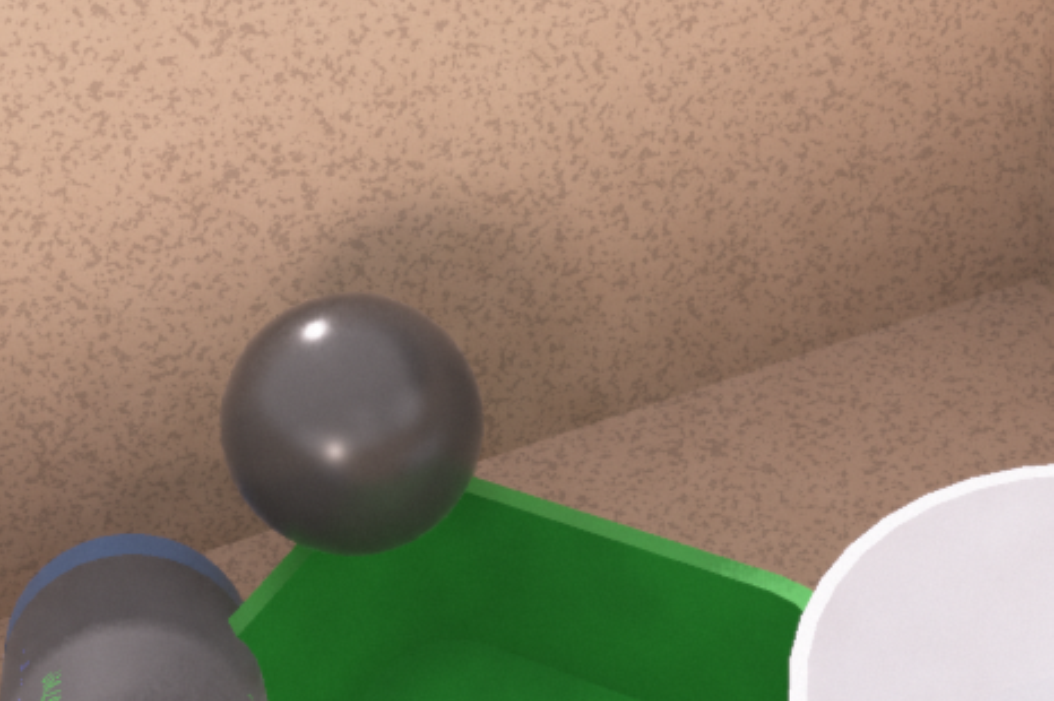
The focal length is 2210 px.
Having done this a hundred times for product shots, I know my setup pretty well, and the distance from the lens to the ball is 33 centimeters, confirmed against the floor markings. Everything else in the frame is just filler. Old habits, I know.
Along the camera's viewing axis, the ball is 33 centimeters out.
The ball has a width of 4.1 centimeters.
